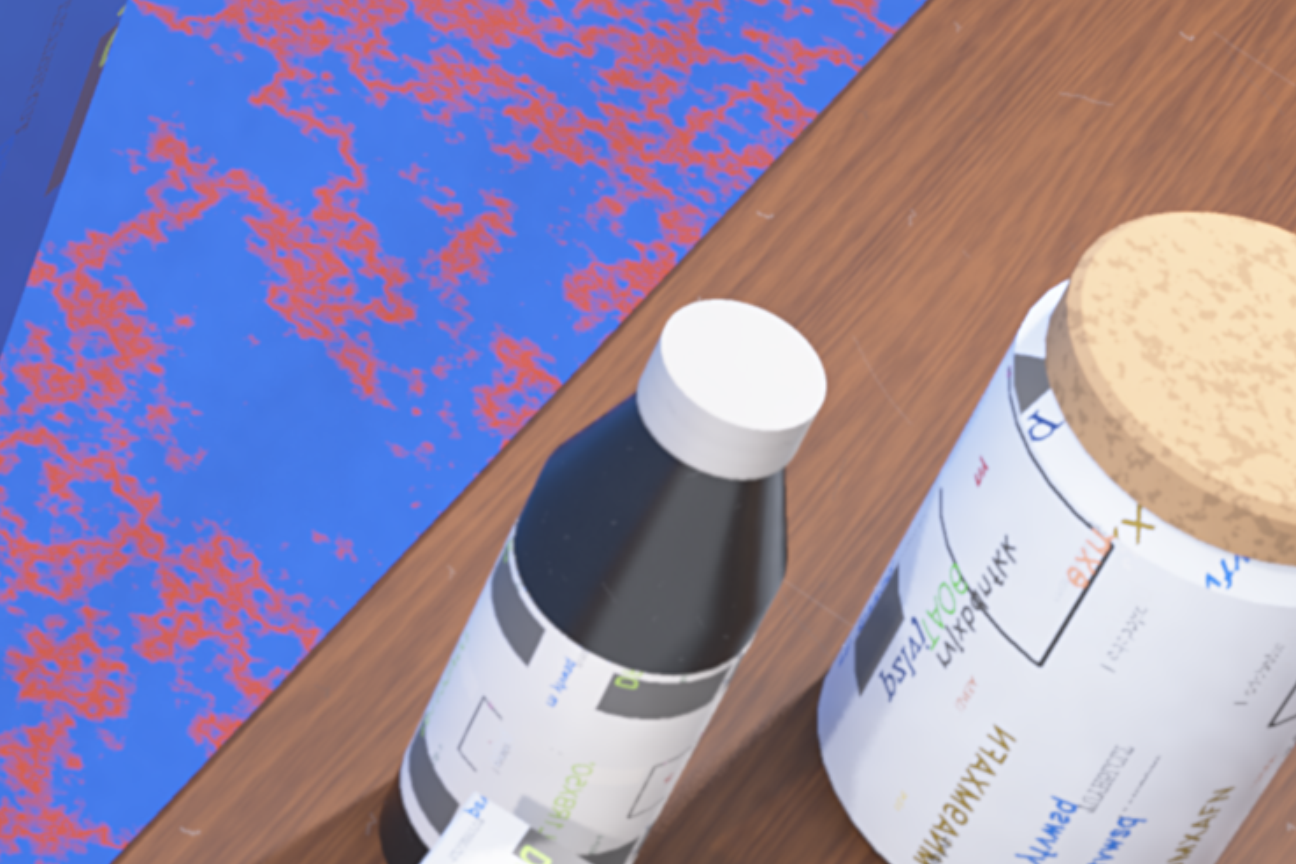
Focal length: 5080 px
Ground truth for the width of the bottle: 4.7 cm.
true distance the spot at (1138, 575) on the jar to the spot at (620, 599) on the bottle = 10.2 cm
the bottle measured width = 4.7 cm
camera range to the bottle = 89.5 cm
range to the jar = 92.8 cm
